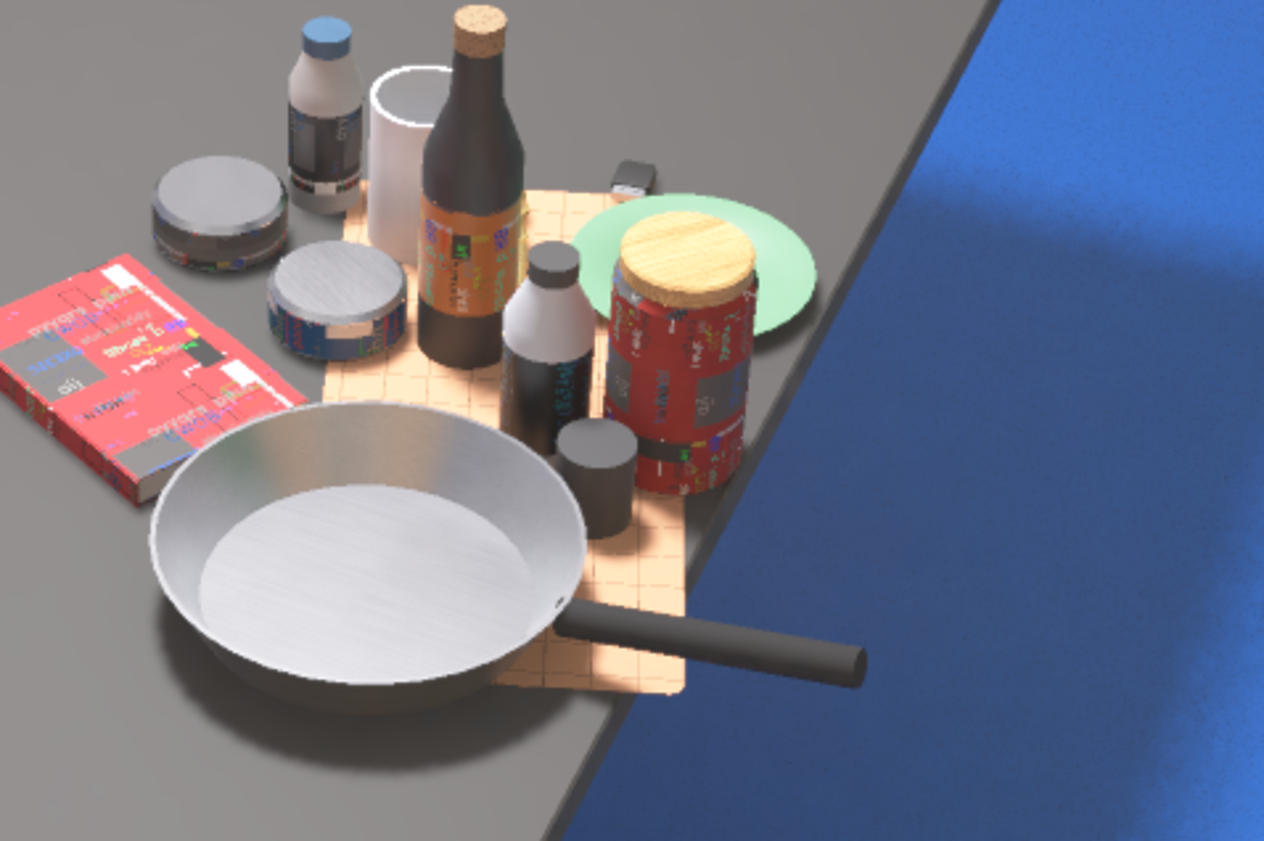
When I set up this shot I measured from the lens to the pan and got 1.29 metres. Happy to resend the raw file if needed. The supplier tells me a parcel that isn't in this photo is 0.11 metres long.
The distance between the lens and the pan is 1.29 metres.
